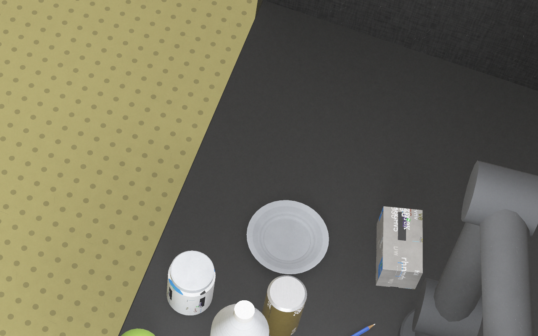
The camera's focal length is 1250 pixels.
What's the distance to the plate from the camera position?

about 2.23 m

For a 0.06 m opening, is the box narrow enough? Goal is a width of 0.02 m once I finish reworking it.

no

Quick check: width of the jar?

about 0.08 m

